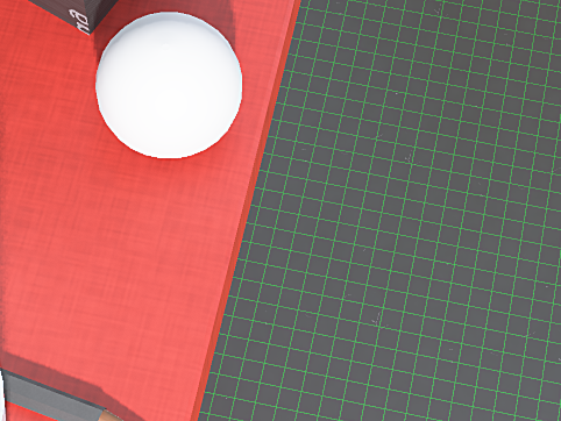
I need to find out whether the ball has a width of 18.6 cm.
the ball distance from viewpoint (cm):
58.9
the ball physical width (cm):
5.5
